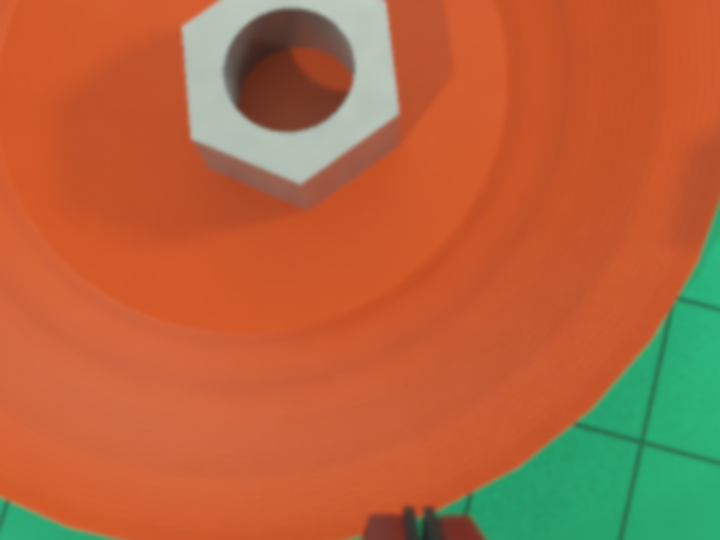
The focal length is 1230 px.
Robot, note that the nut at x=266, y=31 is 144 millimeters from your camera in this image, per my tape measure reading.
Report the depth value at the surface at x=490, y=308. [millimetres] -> 139 millimeters.
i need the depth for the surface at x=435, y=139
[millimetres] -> 148 millimeters from the camera.
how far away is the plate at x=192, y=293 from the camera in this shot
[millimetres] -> That's 145 millimeters.
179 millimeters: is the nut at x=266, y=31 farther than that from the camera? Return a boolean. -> False
